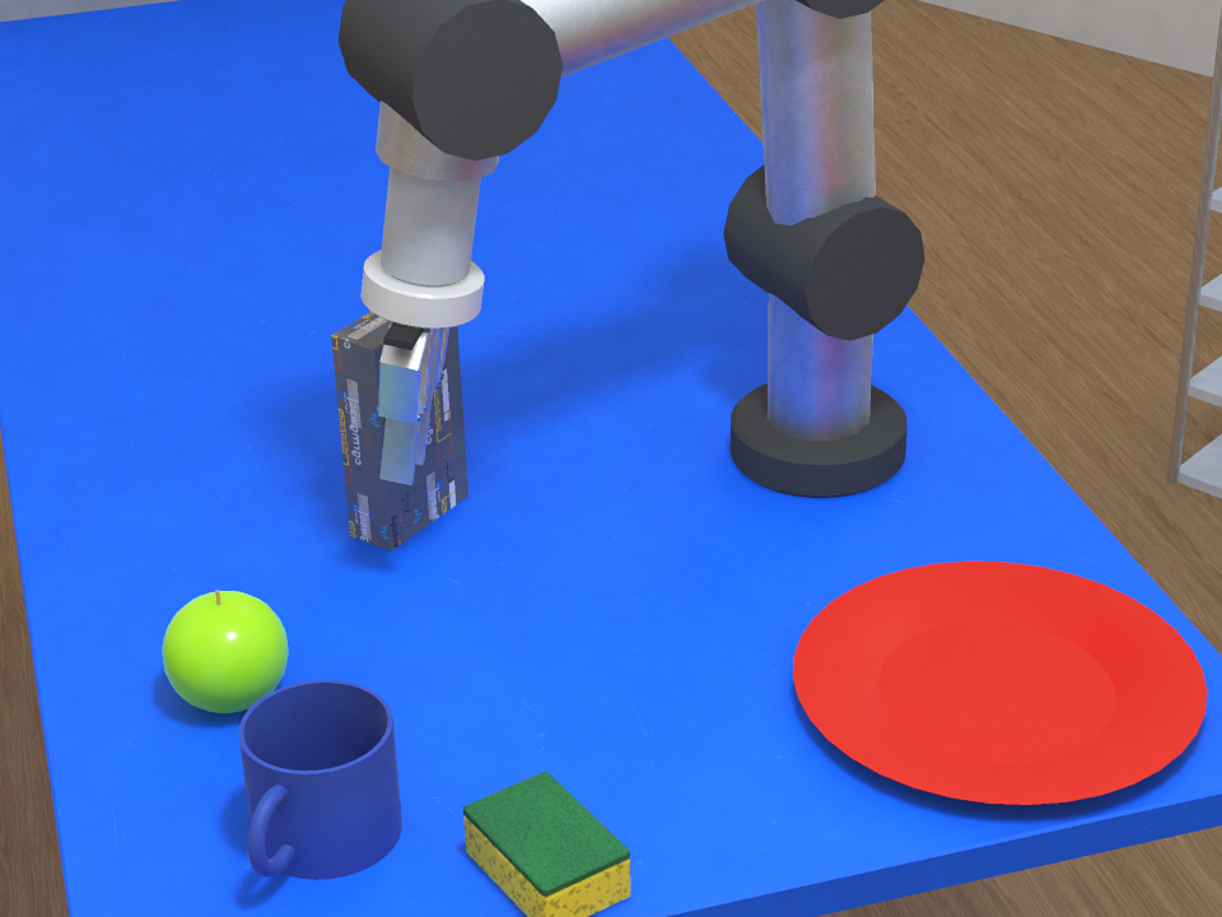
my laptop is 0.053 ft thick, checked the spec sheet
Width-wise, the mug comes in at 0.3 ft.
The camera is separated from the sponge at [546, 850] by 4.4 ft.
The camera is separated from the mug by 4.5 ft.
